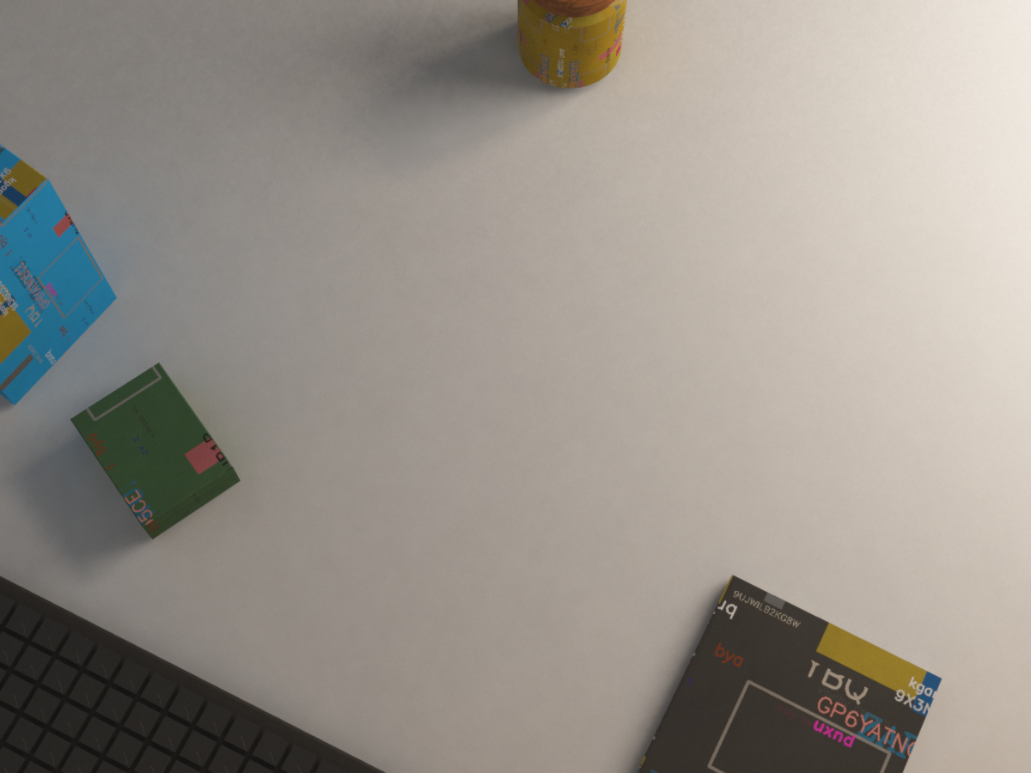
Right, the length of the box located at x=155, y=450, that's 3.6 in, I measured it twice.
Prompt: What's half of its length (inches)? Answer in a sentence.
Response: That comes to 1.8 in.

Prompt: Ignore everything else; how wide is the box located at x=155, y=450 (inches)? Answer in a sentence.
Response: For the box located at x=155, y=450, the width is 2.5 in.

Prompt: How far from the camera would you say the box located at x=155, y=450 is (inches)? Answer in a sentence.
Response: The camera is separated from the box located at x=155, y=450 by 36.4 in.

